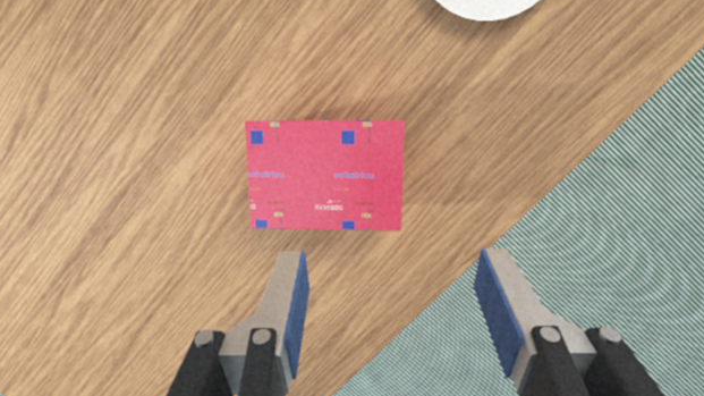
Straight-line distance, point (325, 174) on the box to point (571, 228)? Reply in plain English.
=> 0.982 m or so.
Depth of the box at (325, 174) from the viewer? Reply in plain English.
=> Maybe 0.296 m.
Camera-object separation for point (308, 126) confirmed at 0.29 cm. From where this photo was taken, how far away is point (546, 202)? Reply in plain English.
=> Estimated at 1.016 m.
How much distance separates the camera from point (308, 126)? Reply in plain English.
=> 0.29 cm can't be right. It looks like about 0.29 m.
